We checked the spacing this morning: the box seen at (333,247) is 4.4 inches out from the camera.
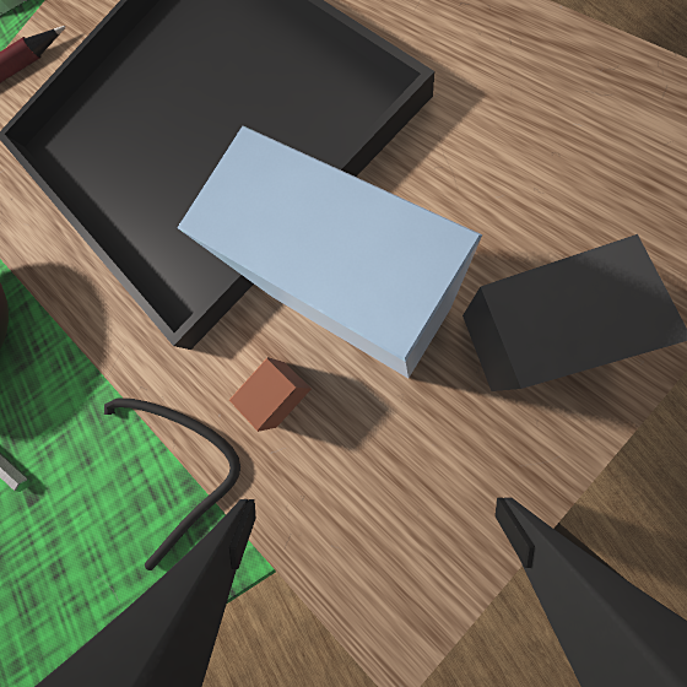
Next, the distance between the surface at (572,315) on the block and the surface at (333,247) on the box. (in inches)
3.7 inches
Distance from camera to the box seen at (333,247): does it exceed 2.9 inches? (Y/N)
Y
